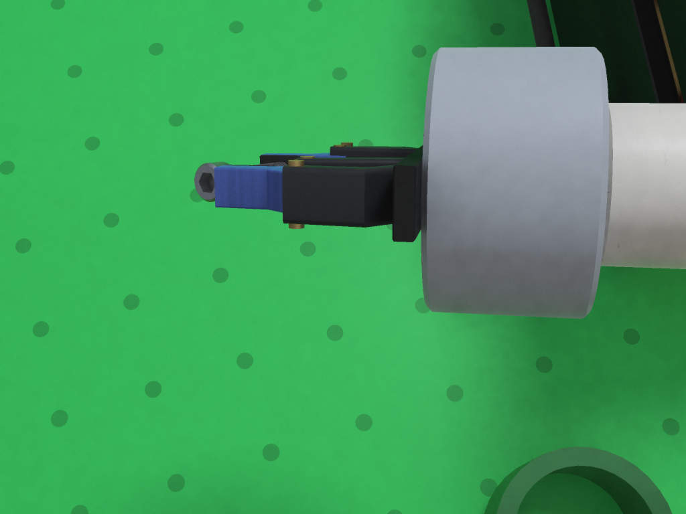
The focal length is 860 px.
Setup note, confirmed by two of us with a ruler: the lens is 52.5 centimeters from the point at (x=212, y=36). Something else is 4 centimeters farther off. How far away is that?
56.5 centimeters
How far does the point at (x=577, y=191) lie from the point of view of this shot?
About 19.9 centimeters
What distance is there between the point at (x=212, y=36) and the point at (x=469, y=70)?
About 34.2 centimeters
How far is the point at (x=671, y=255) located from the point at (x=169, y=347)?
About 30.5 centimeters
